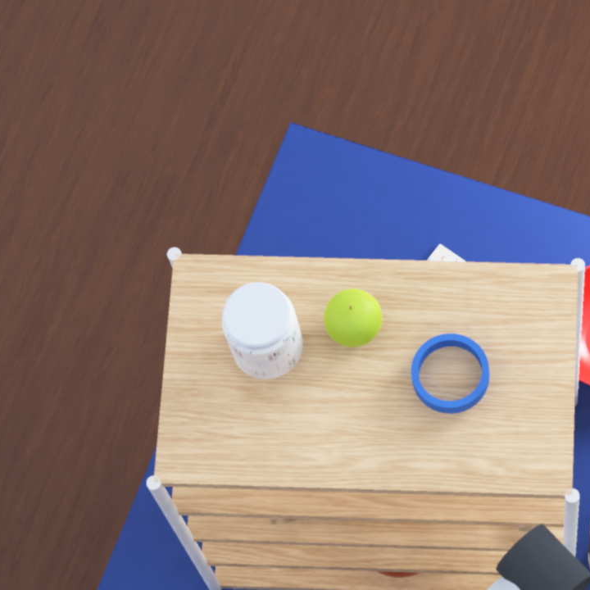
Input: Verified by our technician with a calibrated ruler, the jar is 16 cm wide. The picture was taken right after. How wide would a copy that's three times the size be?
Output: 48 cm
